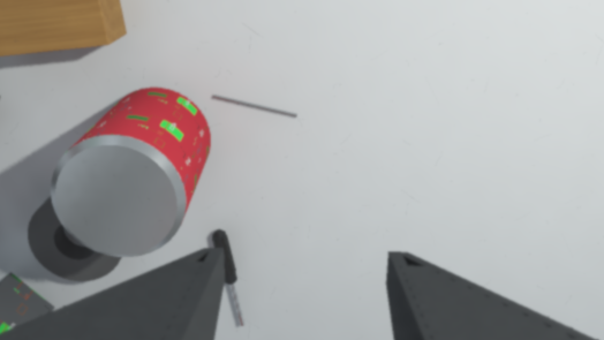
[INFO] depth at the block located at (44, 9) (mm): 349
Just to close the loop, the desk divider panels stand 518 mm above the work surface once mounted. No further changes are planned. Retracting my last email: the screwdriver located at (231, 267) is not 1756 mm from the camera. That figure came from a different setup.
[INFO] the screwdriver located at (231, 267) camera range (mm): 453
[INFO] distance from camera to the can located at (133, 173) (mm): 315
